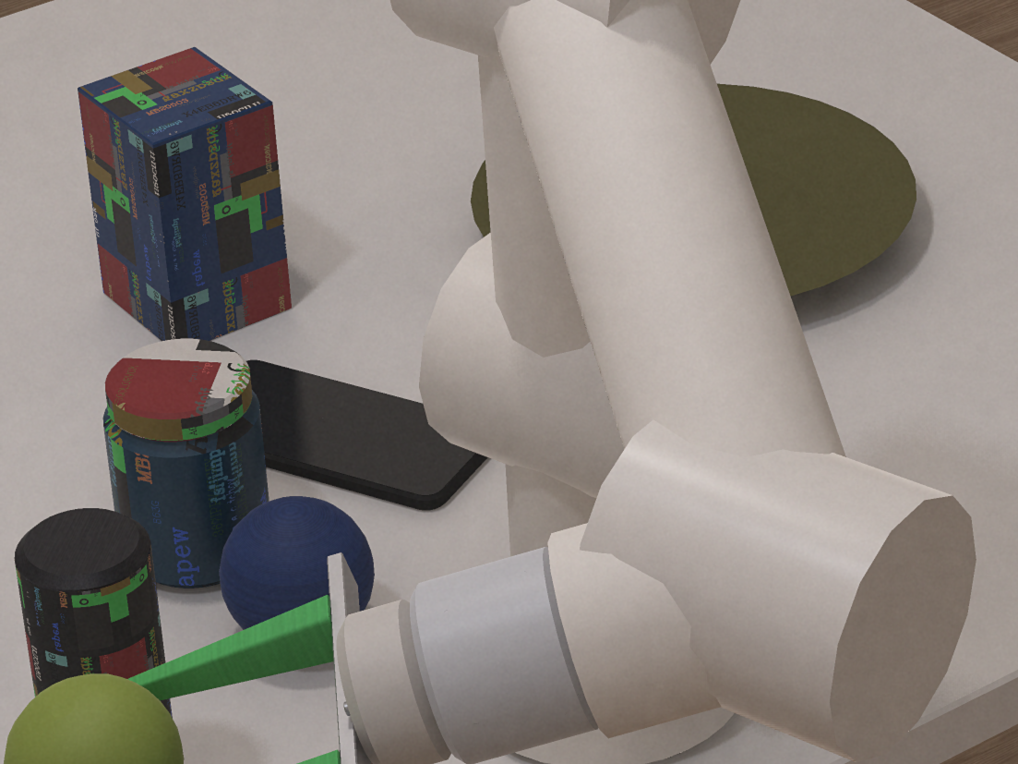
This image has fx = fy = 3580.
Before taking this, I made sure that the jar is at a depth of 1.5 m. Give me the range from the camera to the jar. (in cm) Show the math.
Distance from the camera = 150.0 cm (your figure)
Answer: 150.0 cm
